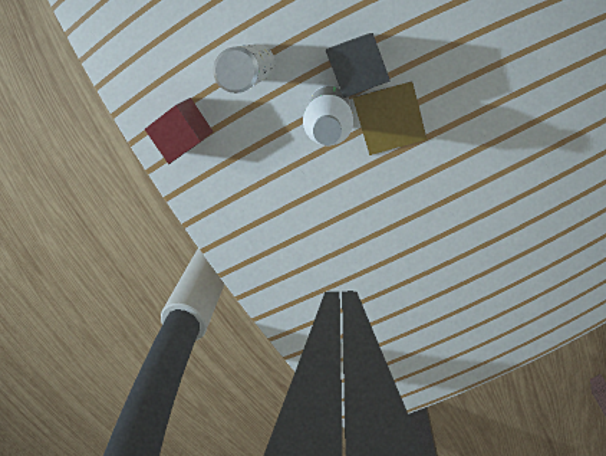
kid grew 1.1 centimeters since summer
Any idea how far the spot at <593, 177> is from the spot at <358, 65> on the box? Roughly 45.4 centimeters.
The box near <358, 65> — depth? Roughly 47.6 centimeters.
